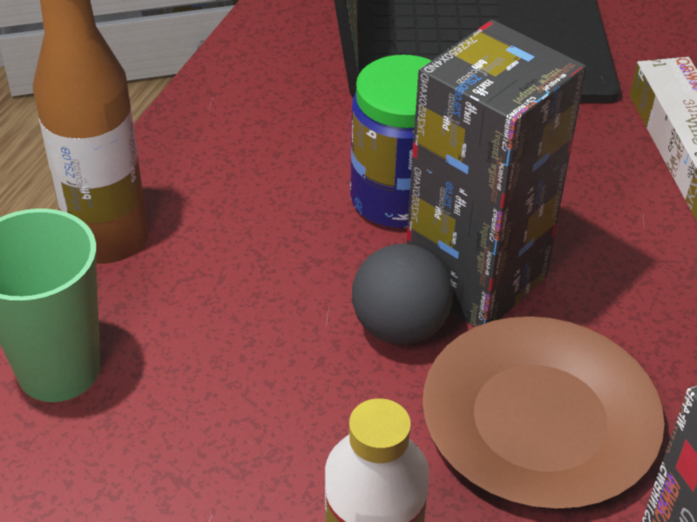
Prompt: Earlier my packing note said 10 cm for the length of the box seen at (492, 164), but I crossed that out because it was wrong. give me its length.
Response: ~19.8 cm

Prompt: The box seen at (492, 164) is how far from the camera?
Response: ~71.5 cm

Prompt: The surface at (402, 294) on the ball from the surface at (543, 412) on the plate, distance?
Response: ~11.7 cm

